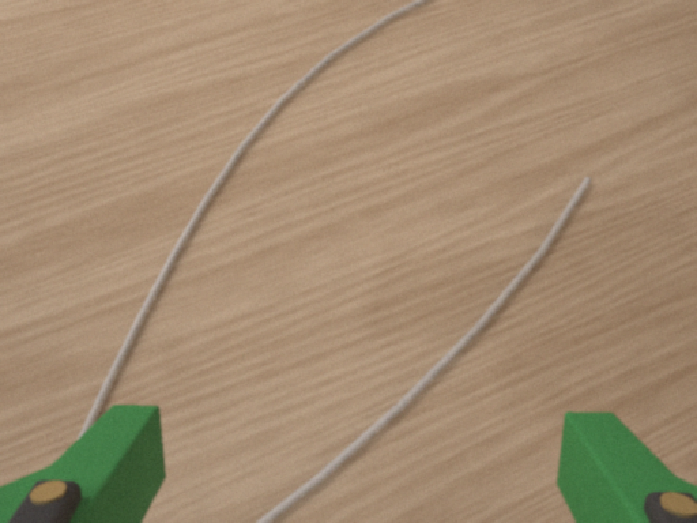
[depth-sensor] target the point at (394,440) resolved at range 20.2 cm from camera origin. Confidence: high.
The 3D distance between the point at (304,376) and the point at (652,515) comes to 14.7 cm.
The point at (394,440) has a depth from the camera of 20.2 cm.
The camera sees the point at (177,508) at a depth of 19.1 cm.
